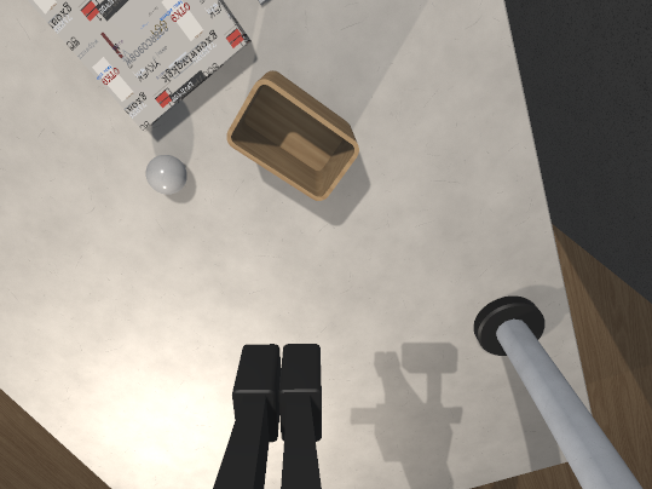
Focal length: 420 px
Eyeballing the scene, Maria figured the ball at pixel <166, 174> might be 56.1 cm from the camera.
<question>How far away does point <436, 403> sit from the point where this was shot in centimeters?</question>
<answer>66.1 cm</answer>
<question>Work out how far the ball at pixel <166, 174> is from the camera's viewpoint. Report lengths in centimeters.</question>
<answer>44.5 cm</answer>
